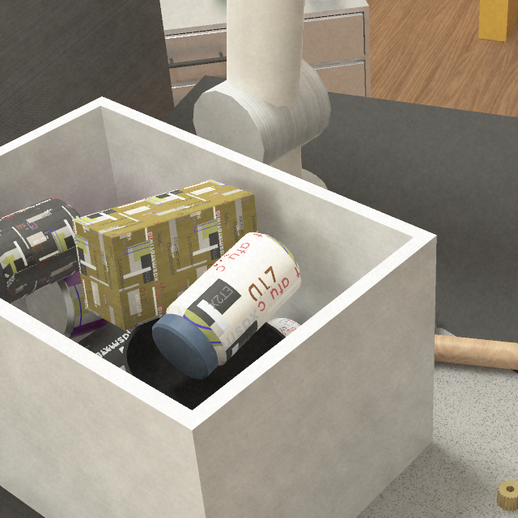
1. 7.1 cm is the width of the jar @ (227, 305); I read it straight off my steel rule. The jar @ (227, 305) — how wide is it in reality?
7.1 cm
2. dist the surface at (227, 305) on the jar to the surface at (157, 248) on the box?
8.7 cm
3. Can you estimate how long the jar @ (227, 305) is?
14.6 cm
